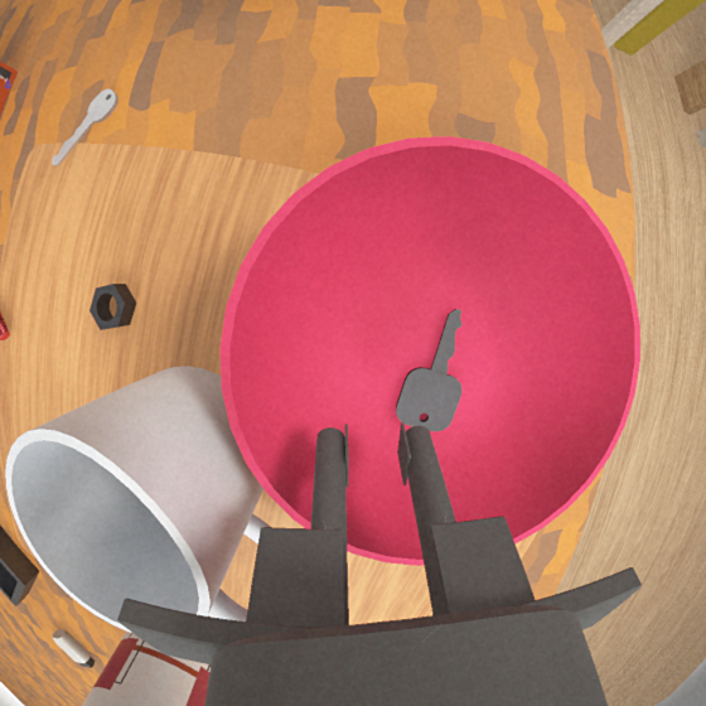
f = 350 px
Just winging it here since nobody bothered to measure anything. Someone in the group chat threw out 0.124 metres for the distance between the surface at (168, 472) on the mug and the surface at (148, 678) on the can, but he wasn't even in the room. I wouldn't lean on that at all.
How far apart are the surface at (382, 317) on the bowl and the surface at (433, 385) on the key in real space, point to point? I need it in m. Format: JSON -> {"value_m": 0.033}
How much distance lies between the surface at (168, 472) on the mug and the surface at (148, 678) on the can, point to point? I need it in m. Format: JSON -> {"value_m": 0.161}
